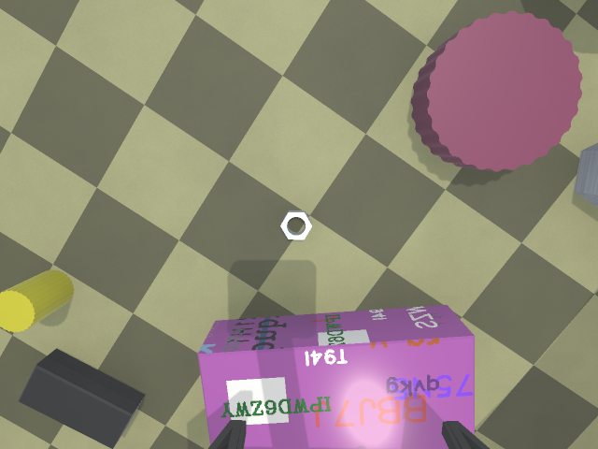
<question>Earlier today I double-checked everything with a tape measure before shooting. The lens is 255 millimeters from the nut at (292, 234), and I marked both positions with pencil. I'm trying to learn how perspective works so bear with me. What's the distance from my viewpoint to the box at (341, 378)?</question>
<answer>230 millimeters</answer>
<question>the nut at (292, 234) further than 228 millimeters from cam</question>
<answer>yes</answer>
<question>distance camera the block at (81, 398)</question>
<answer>262 millimeters</answer>
